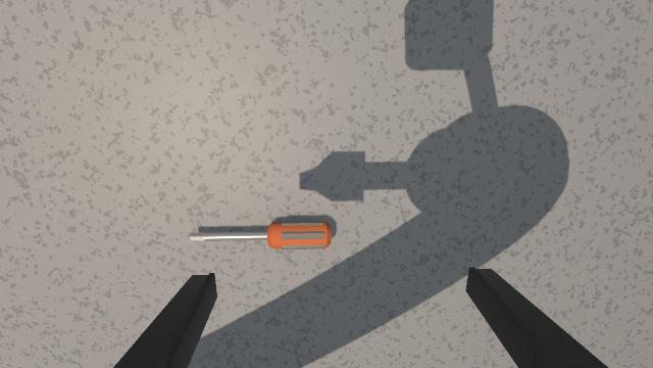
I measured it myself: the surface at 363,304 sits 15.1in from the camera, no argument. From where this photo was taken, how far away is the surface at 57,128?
12.4in
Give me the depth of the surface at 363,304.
15.1in
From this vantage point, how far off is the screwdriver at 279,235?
12.9in
